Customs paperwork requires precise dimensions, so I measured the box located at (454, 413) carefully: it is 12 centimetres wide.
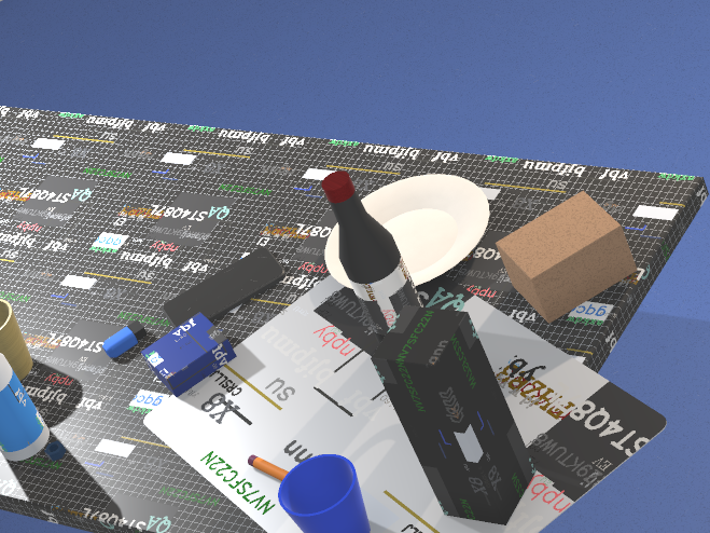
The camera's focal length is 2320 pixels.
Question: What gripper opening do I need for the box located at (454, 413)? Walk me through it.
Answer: True size = 12.0 cm (from the question)
So the width is 12.0 cm.
